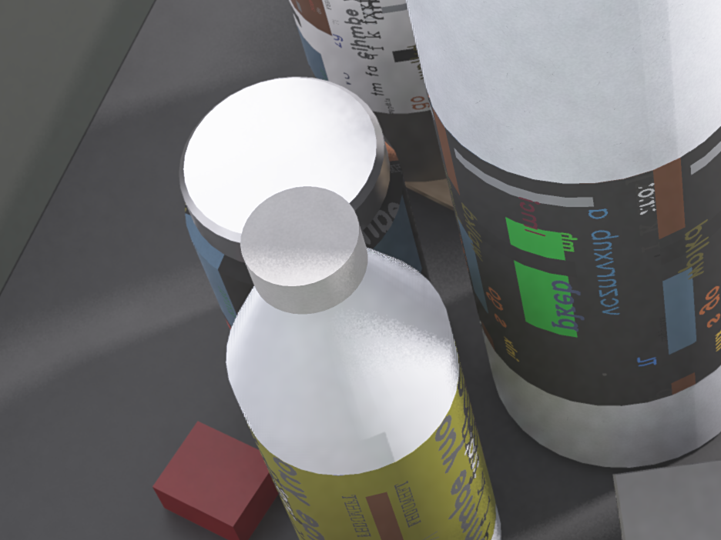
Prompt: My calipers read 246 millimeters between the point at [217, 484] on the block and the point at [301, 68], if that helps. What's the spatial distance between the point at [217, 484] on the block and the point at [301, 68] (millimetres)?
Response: 246 millimeters

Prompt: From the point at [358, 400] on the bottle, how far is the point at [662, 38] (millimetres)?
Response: 164 millimeters

